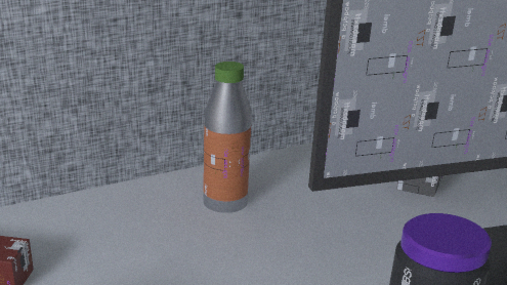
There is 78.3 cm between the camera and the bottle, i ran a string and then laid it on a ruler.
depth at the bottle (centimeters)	78.3
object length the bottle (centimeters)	16.6
